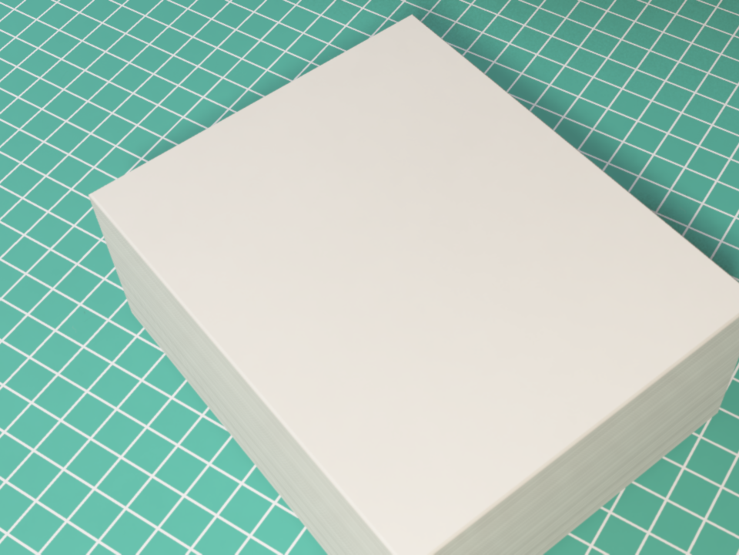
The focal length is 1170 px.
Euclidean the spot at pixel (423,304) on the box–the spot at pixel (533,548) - 3.2 in.
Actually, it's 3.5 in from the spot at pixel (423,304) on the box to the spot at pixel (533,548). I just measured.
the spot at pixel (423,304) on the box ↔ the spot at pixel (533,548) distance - 3.5 in.
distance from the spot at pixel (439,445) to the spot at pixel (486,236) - 3.1 in.
